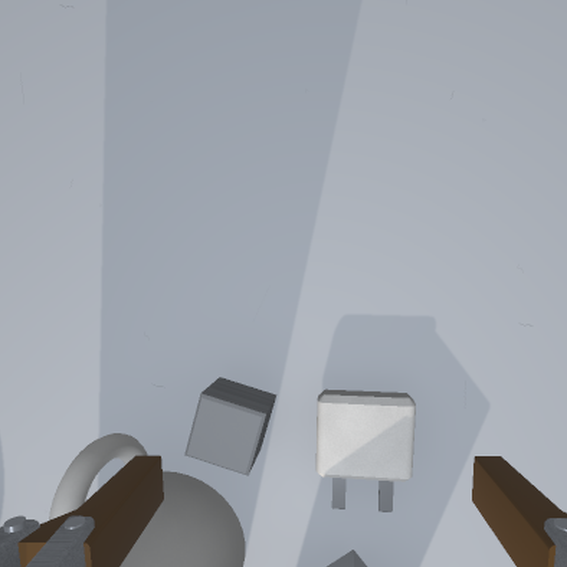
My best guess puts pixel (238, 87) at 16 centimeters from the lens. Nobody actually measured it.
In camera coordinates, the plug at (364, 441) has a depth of 17 centimeters.
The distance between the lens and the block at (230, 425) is 17 centimeters.
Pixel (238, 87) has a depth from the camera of 19 centimeters.
